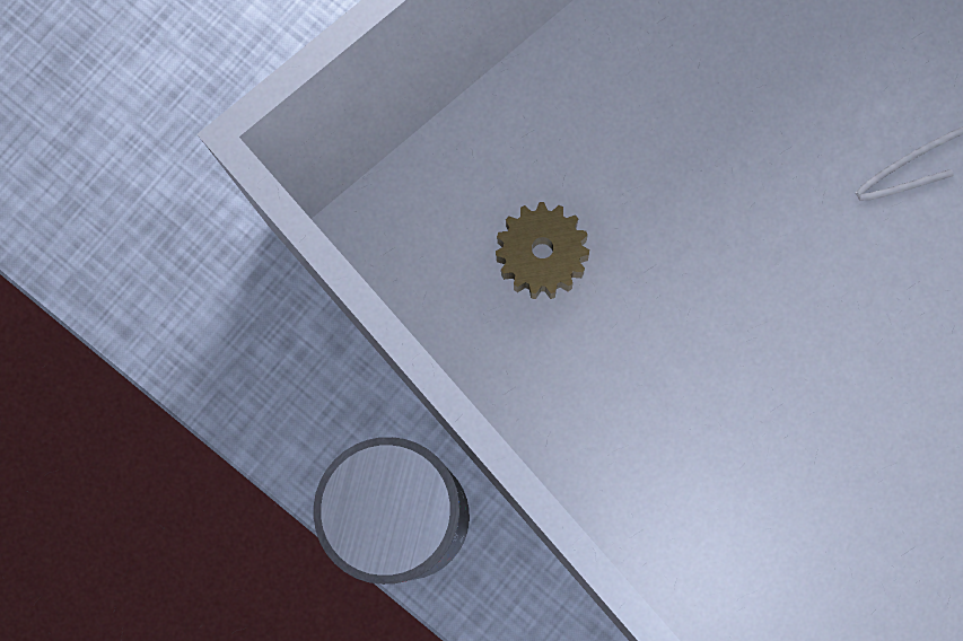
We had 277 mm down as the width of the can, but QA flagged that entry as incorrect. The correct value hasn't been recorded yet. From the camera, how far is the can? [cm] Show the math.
Real size ~ 6.8 cm
Edge pixels: (315, 524), (464, 495)
Apparent size = sqrt((464 - 315)**2 + (524 - 495)**2) = 152 px
Focal length ~ 1380 px
Depth = focal length * real size / apparent size = 1380 * 6.8 / 152 = 61.7 cm
